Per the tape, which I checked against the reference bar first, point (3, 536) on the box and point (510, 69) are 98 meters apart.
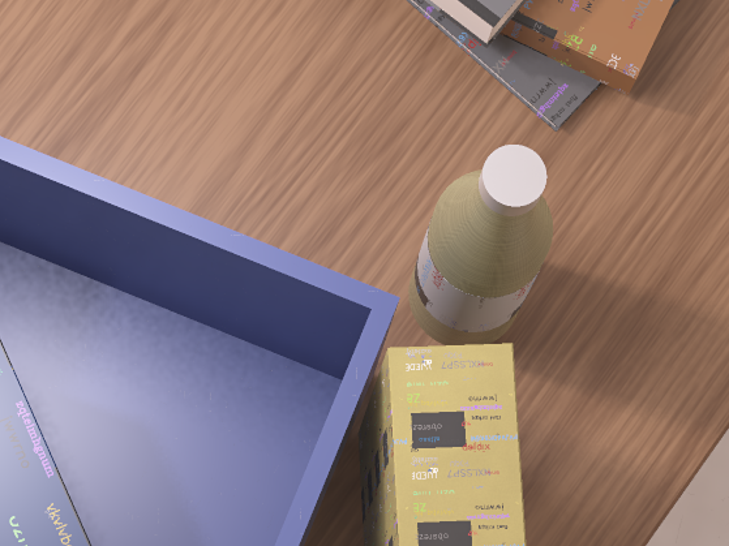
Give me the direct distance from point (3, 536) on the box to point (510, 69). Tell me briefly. 98 meters can't be right. It looks like about 0.39 meters.
